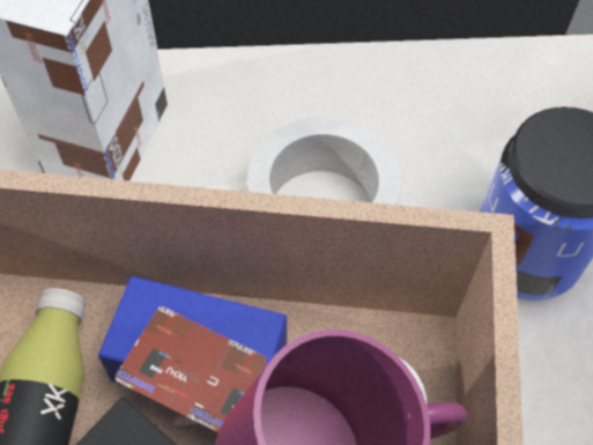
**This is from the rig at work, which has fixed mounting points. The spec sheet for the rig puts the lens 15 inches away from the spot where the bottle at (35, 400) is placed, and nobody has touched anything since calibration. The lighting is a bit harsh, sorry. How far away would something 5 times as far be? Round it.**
75 inches

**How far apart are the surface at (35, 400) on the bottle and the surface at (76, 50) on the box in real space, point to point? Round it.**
about 6 inches

